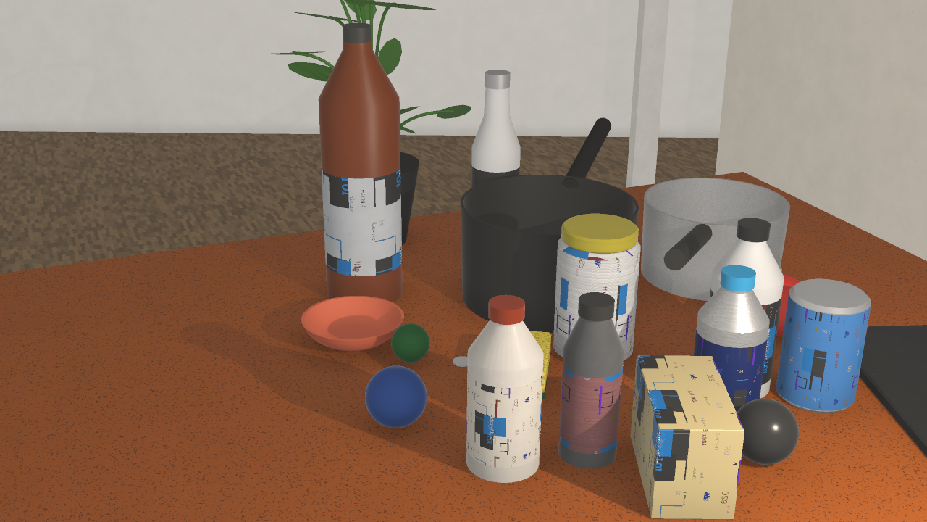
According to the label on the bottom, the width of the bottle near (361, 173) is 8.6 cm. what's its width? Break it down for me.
Actual size = 8.6 cm, as given
So the width is 8.6 cm.
